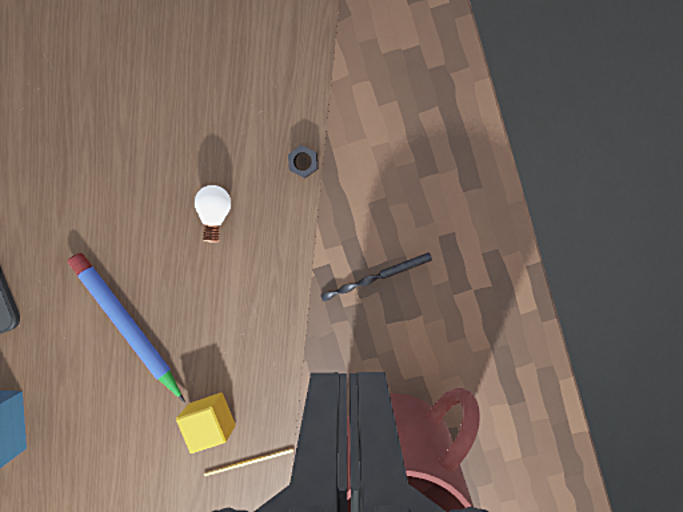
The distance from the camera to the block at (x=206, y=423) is 35.4 cm.
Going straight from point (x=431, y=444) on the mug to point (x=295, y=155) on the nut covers 20.7 cm.
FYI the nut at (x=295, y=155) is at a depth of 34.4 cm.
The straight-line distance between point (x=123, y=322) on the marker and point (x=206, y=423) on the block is 9.5 cm.
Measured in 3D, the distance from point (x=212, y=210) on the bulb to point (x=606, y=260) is 95 cm.
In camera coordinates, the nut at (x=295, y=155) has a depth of 34.4 cm.
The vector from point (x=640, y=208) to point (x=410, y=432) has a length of 93.4 cm.
